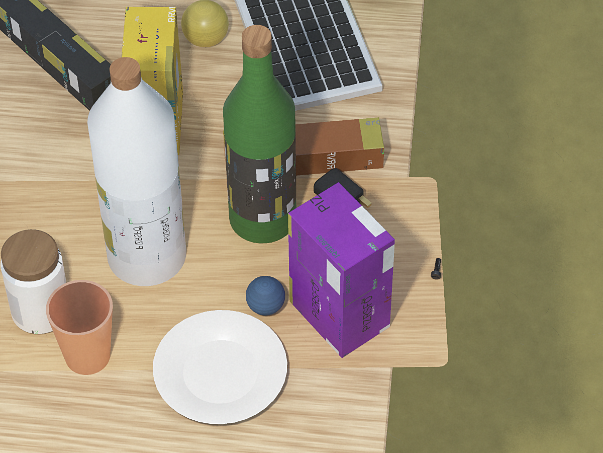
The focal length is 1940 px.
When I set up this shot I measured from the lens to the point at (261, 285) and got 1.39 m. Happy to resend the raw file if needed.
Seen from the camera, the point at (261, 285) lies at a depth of 1.39 m.
